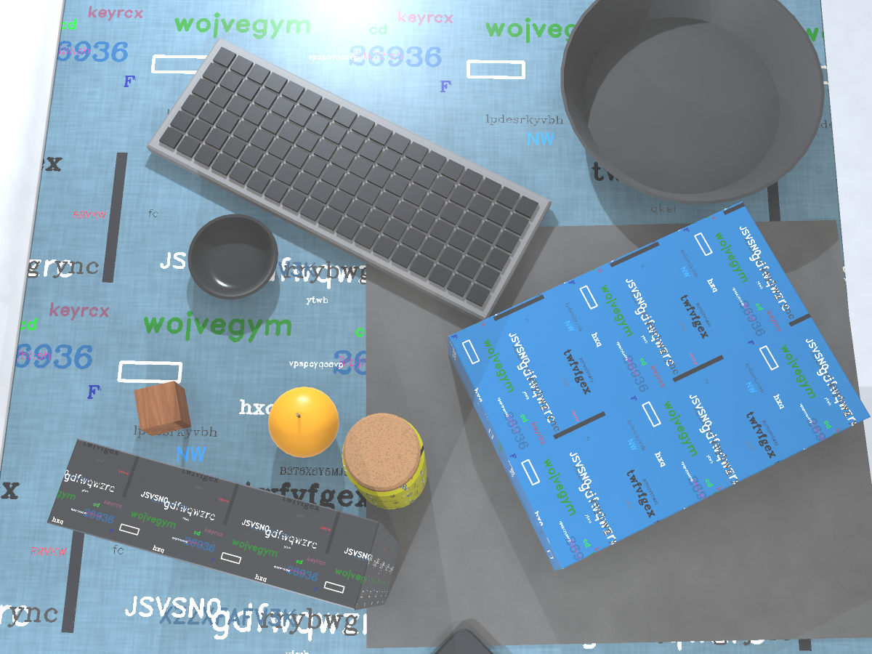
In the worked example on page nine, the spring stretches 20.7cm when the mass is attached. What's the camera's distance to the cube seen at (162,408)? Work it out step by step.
Actual size ≈ 4.0 cm
Opposite edges: (138, 414), (186, 403)
Size in pixels = √((186 - 138)² + (414 - 403)²) = 49 px
Focal length ≈ 990 px
Distance = focal length × actual size / size in pixels = 990 × 4.0 / 49 = 80.8 cm
